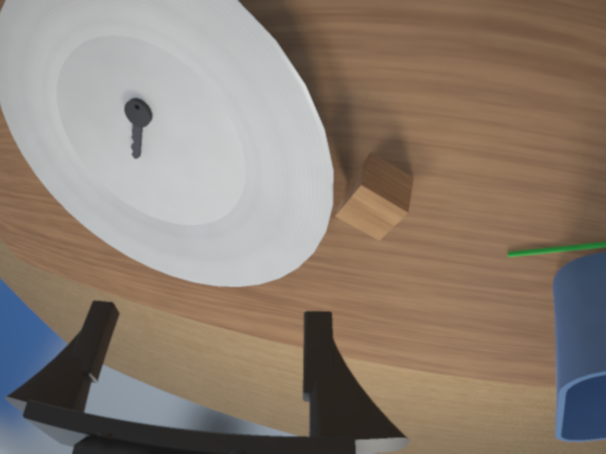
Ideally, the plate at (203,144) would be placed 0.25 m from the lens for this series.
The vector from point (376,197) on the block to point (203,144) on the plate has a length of 0.11 m.
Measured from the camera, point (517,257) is 0.22 m away.
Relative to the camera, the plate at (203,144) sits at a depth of 0.23 m.
